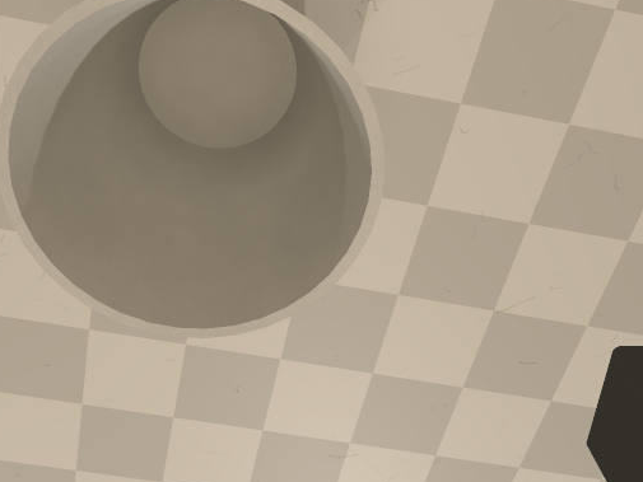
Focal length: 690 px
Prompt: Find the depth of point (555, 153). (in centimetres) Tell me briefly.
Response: About 27 centimetres.

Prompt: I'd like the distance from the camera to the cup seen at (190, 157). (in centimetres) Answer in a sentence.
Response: I'd estimate 25 centimetres.

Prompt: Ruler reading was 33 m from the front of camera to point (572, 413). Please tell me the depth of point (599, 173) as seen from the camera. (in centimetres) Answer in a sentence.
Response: Its depth is about 28 centimetres.

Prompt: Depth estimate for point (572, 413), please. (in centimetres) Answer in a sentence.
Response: That 33 m doesn't fit this picture. I'd estimate 33 centimetres.

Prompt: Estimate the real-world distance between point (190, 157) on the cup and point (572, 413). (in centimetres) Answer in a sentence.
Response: That's roughly 22 centimetres.

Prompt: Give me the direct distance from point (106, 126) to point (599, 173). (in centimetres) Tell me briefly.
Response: Estimated: 19 centimetres.

